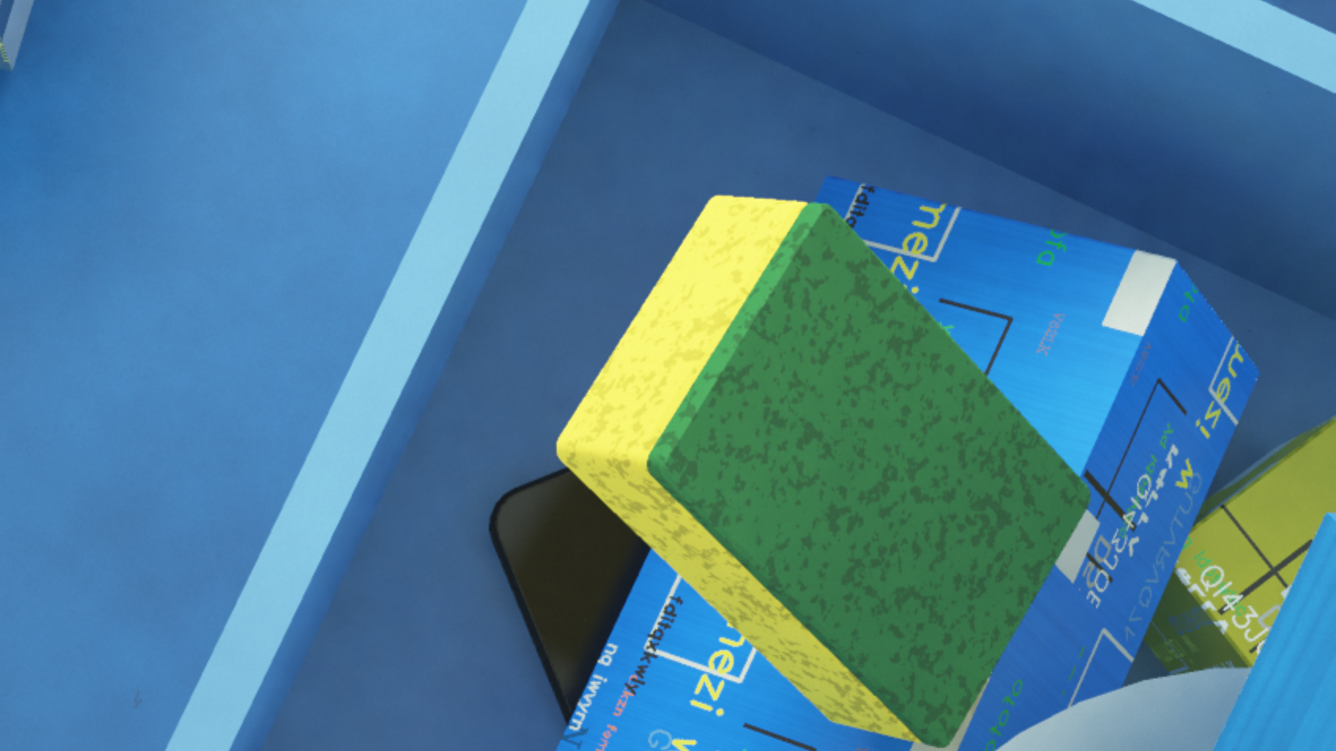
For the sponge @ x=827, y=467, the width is 3 inches.
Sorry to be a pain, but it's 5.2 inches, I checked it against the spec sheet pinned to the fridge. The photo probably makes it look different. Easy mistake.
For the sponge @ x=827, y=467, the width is 5.2 inches.
